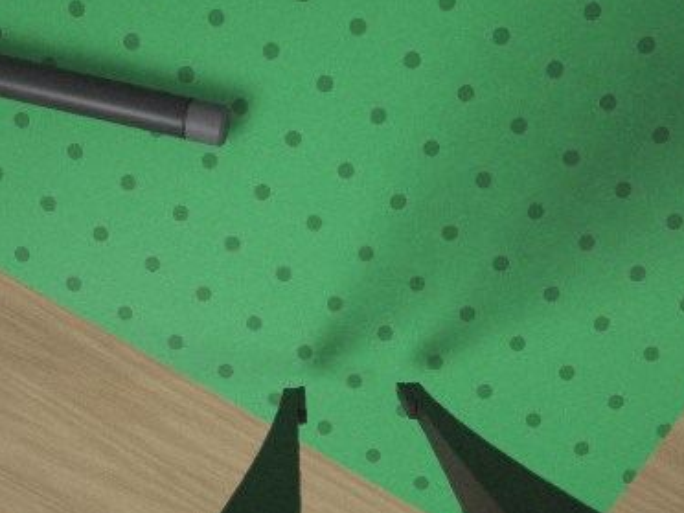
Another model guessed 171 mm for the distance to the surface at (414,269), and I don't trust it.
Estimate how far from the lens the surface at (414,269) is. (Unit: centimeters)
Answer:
16.9
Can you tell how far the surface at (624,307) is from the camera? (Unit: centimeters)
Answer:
17.6
